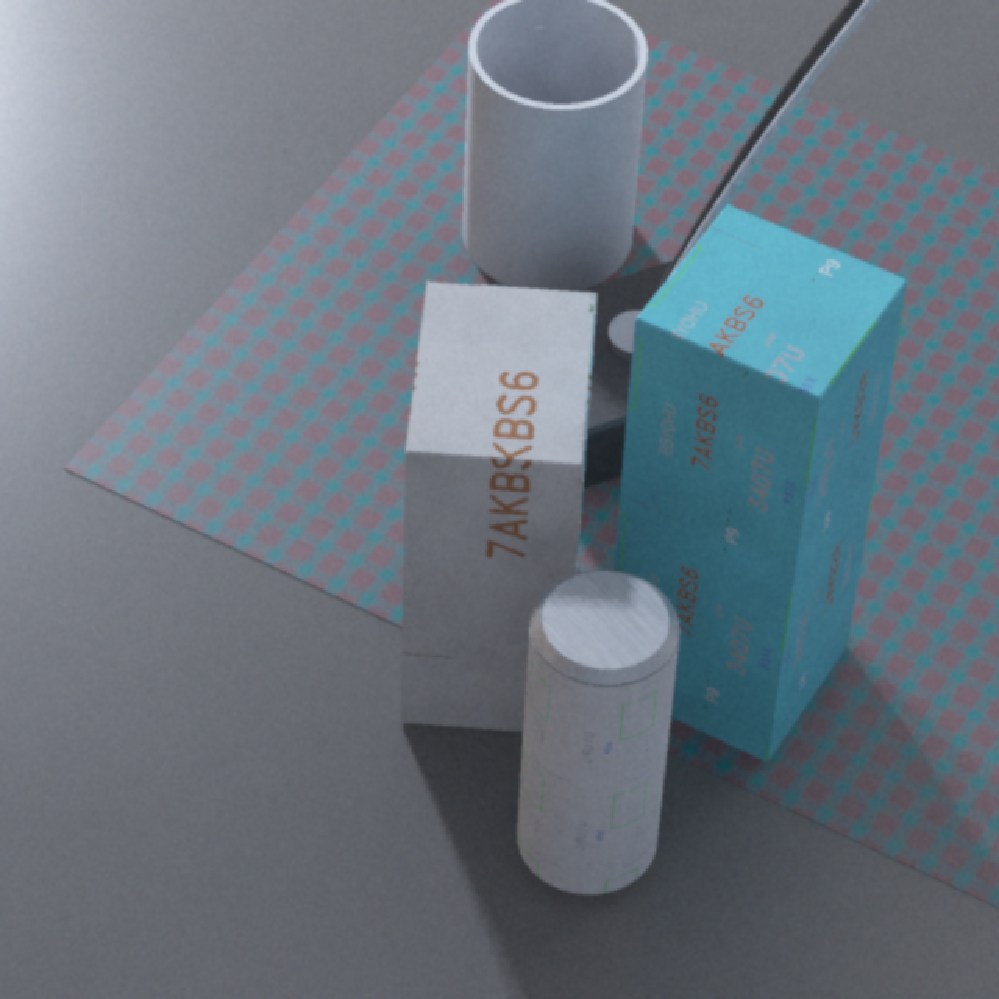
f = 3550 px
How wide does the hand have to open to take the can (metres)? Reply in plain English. Width-wise, the can comes in at 0.05 metres.
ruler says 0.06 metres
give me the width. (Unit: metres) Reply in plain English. Edge to edge, the can spans 0.06 metres.
